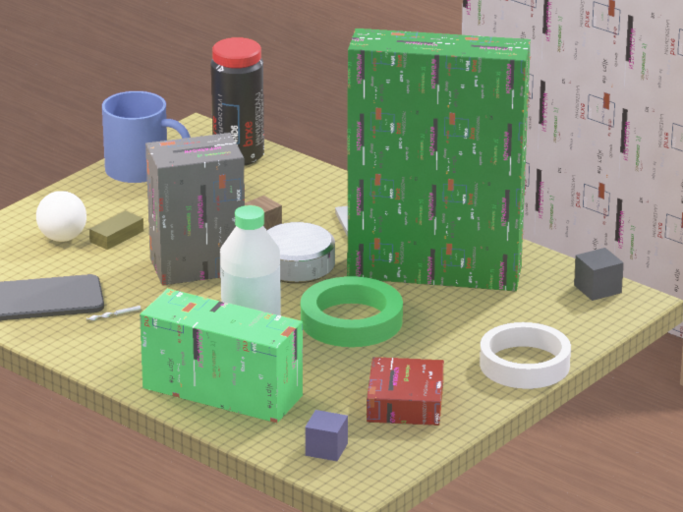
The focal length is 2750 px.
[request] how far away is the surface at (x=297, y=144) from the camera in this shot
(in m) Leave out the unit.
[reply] 5
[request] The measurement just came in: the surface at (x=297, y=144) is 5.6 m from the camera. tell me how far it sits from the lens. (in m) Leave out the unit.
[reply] 5.6
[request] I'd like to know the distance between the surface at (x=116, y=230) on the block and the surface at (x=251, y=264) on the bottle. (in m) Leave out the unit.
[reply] 0.3
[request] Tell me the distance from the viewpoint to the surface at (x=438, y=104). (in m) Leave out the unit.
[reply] 3.3
